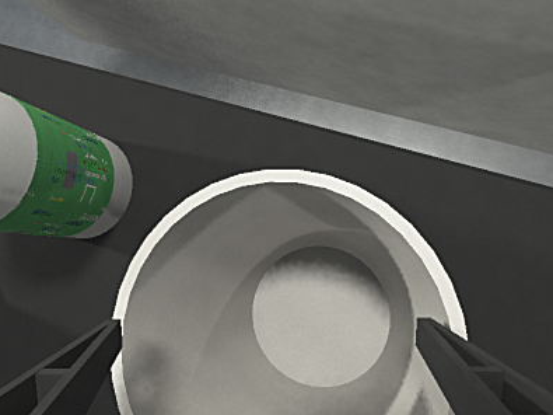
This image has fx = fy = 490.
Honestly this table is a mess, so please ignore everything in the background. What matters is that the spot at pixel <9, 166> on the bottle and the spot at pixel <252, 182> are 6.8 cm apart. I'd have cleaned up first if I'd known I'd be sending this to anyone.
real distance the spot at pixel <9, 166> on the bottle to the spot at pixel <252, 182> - 6.8 cm
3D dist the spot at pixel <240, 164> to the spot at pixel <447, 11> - 43.6 cm
